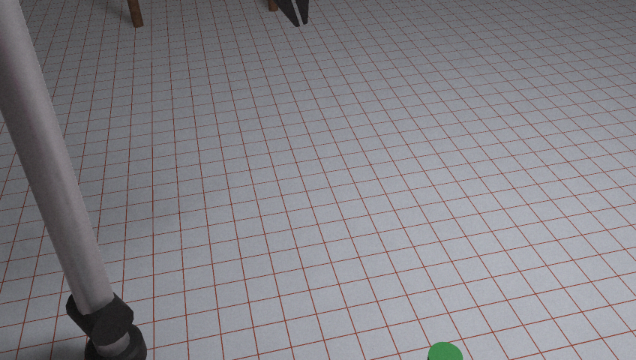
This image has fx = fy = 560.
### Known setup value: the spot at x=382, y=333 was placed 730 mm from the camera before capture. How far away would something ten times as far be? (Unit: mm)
7300 mm

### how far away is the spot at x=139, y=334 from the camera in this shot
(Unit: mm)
700 mm

